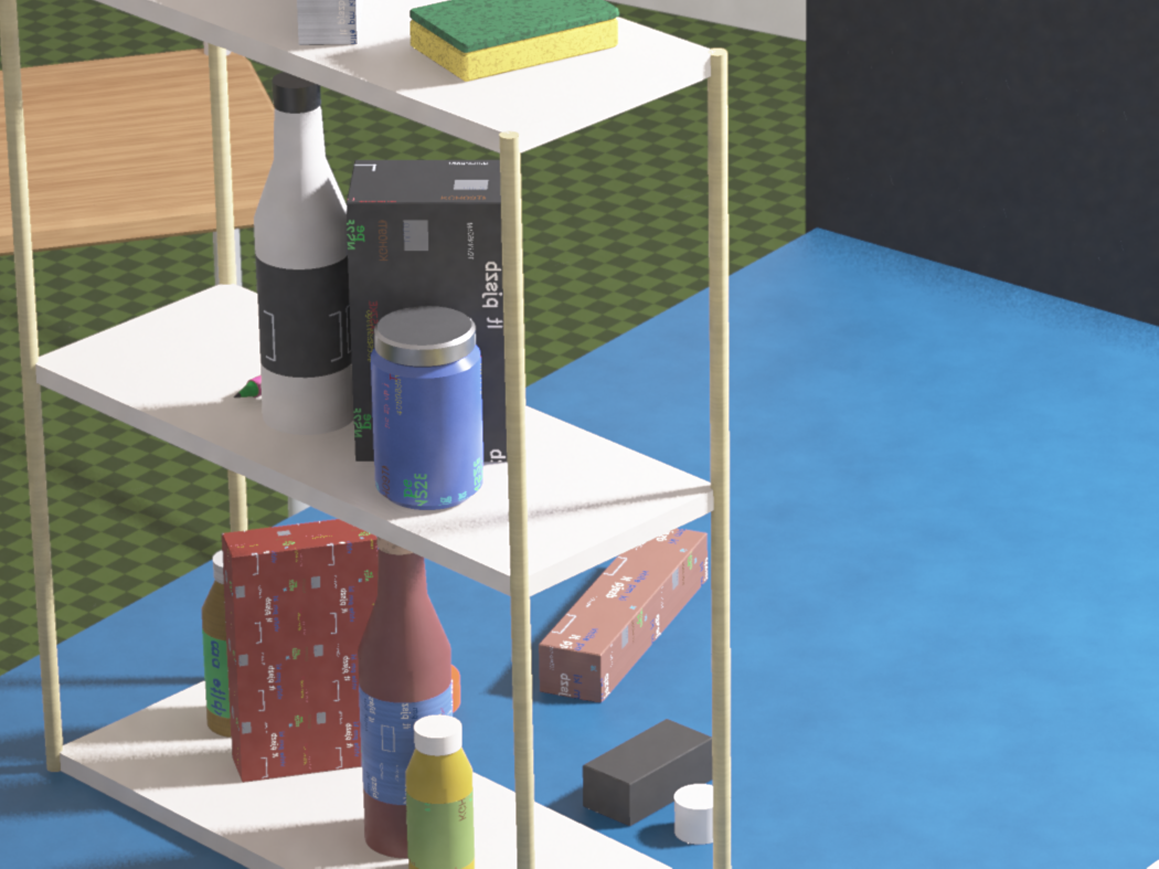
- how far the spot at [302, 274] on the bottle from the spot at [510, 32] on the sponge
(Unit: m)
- 0.27 m
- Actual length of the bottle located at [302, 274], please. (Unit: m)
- 0.24 m
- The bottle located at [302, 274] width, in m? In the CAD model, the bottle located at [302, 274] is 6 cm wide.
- 0.06 m
